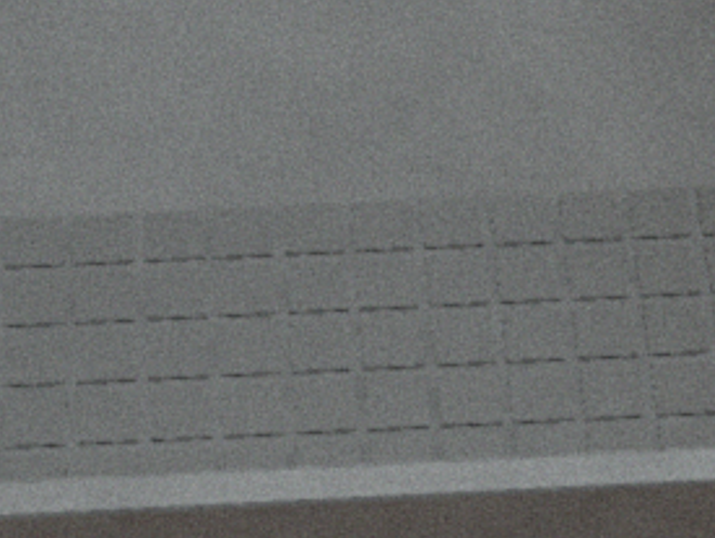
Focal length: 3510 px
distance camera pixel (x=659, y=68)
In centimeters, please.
98.8 cm
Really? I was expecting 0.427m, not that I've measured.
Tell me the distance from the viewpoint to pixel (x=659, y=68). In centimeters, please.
98.8 cm
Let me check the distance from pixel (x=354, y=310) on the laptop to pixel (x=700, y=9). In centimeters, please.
14.3 cm
